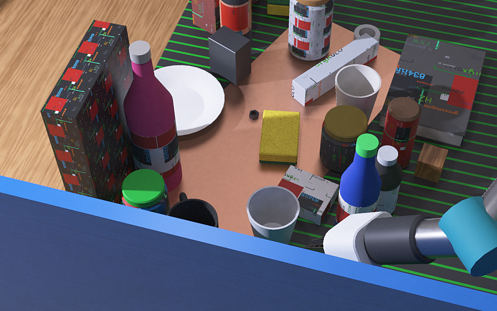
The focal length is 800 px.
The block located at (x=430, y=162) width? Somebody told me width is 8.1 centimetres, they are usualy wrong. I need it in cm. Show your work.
Distance from the camera ≈ 133.1 cm
Edges: (418, 158), (443, 166)
Span in pixels = √((443 - 418)² + (166 - 158)²) = 26 px
Real span = distance from the camera · span in pixels / focal length = 133.1 · 26 / 800 = 4.3 cm
